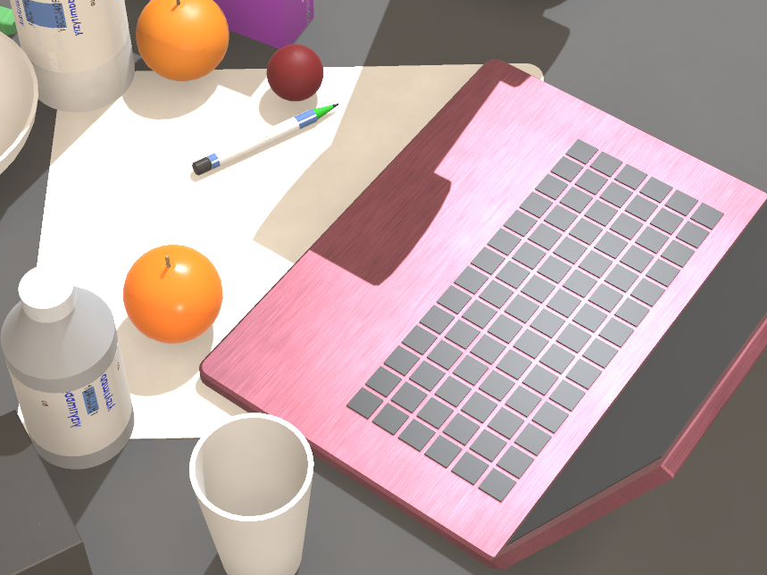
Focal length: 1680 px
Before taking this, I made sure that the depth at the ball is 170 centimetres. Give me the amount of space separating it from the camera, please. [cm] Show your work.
Distance = 170.0 cm (given)
There's nothing to calculate: the depth is 170.0 cm.
